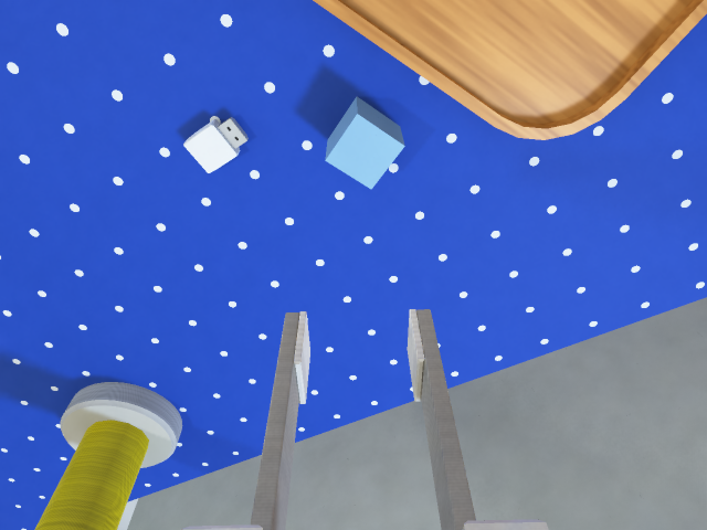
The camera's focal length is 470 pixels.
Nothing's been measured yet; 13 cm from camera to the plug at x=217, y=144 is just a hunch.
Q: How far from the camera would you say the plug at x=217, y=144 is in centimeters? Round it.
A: 25 cm
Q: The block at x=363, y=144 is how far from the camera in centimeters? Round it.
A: 23 cm
